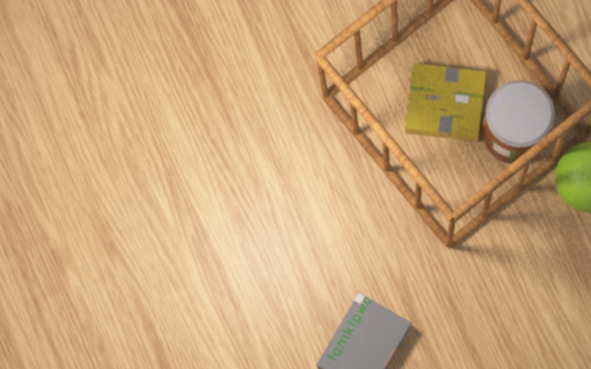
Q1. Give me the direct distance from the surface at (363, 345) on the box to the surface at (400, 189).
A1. 0.6 feet

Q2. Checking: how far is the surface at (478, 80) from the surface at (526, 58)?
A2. 0.2 feet

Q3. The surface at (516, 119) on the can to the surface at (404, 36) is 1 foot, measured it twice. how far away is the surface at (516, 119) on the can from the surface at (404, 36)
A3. 1 foot

